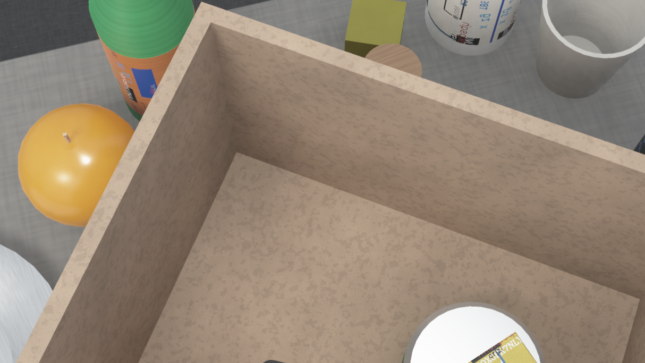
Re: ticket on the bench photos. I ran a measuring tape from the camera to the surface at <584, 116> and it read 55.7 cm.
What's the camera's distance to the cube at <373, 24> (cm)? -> 54.5
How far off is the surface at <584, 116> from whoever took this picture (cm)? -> 55.7
